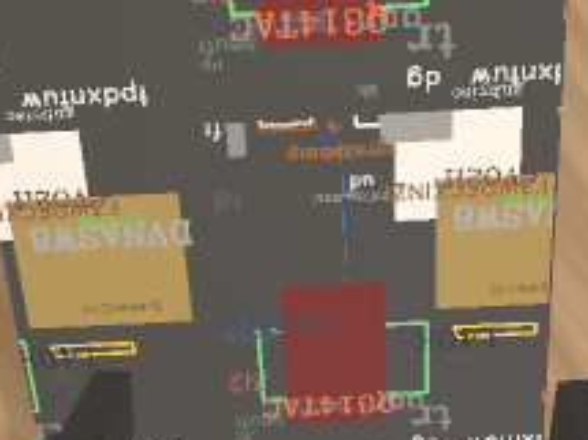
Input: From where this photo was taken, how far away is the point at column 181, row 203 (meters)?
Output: 0.208 m
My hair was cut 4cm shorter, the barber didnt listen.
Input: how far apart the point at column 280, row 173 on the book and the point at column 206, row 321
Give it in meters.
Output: 0.044 m
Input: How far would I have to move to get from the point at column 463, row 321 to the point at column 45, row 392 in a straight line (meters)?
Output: 0.109 m
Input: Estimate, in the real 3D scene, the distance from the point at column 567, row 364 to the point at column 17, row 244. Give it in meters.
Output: 0.149 m
